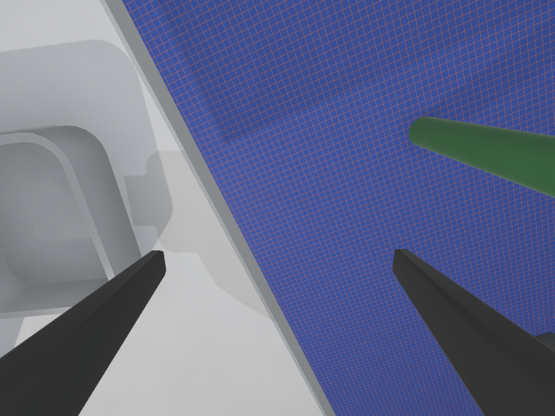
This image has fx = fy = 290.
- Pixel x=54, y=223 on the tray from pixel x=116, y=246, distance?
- 5.6 cm.
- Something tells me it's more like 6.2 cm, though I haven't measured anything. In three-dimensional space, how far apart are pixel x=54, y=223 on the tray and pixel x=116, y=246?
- 5.6 cm.
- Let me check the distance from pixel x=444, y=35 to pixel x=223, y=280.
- 92.6 cm.
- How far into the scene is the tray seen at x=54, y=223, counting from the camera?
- 19.7 cm.
